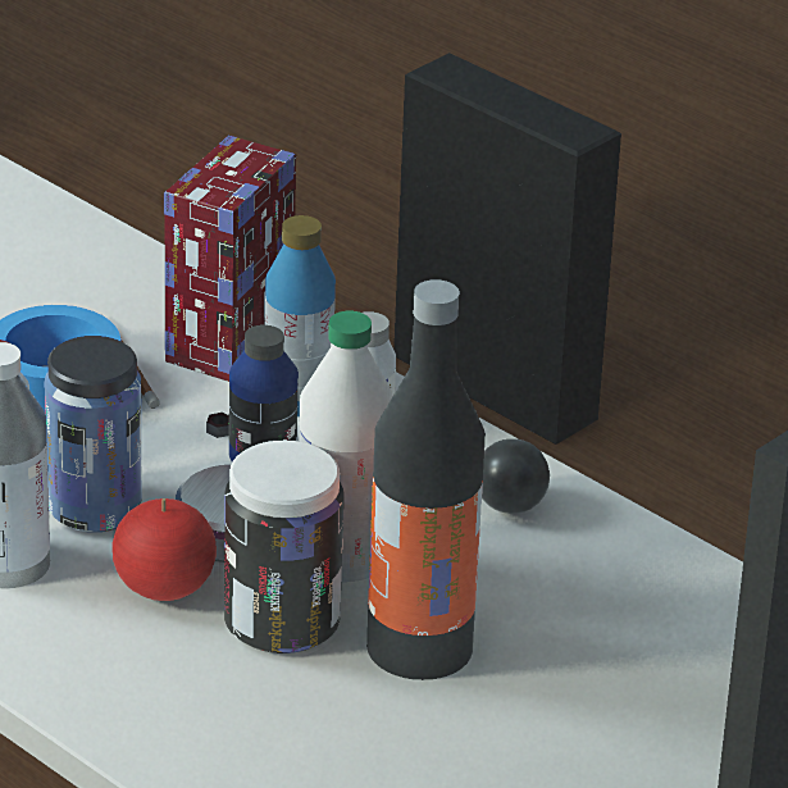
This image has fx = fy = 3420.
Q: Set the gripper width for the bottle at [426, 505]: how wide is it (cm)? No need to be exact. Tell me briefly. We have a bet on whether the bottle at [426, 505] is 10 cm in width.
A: Around 8 cm, I'd say.
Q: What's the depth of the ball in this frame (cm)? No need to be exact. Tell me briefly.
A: About 255 cm.
